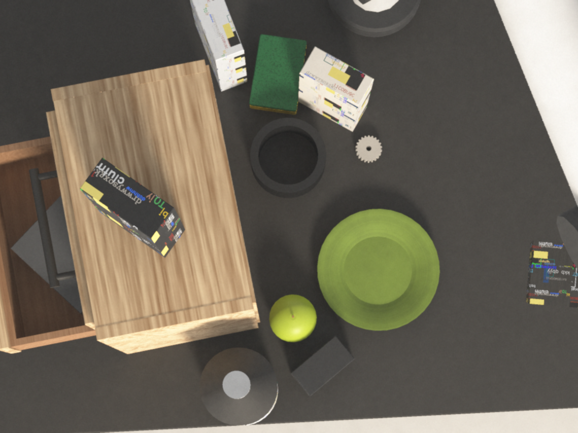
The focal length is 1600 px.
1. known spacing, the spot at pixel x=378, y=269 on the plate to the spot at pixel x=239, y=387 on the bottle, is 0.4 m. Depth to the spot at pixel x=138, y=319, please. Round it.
approximately 1.8 m
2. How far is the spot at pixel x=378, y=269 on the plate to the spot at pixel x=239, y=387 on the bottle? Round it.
0.4 m
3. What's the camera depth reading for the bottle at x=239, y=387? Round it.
approximately 1.8 m
